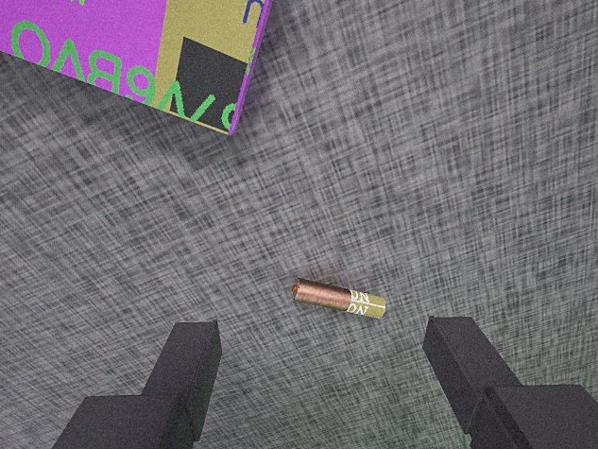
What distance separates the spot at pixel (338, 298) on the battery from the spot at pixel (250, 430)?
12.8cm

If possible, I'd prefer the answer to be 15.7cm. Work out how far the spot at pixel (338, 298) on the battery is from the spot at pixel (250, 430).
About 12.8cm.

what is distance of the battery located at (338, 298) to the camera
It's roughly 13.9cm from the lens.

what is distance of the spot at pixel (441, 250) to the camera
Maybe 14.1cm.

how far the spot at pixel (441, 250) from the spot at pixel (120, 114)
About 14.5cm, straight-line.

